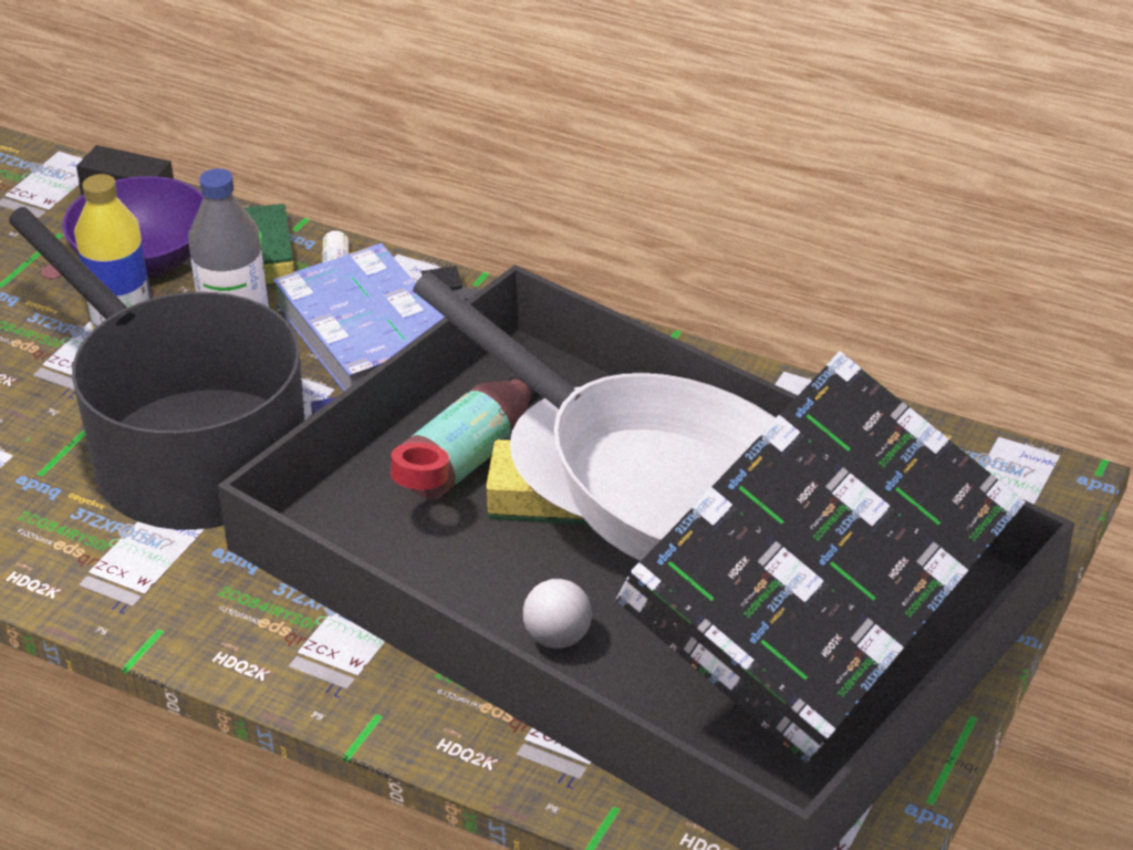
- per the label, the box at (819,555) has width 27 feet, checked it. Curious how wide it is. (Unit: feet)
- 27 feet can't be right. It looks like about 0.6 feet.
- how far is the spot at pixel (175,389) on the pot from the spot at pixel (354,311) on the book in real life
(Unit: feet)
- They're about 0.6 feet apart.
